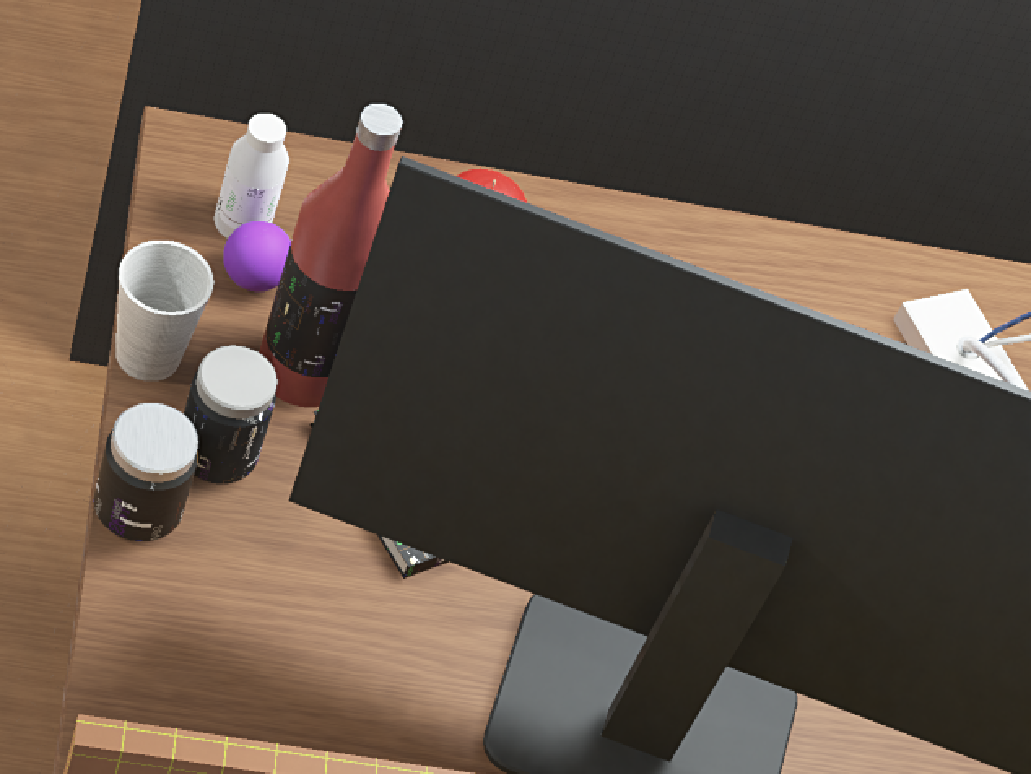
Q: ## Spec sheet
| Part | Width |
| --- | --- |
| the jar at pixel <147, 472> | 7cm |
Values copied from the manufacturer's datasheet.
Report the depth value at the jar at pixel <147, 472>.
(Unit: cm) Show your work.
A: Real size = 7.0 cm (given)
Edges: (103, 461), (191, 483)
Apparent size = sqrt((191 - 103)**2 + (483 - 461)**2) = 91 px
Focal length ~ 2860 px
Depth = focal length * real size / apparent size = 2860 * 7.0 / 91 = 220.0 cm
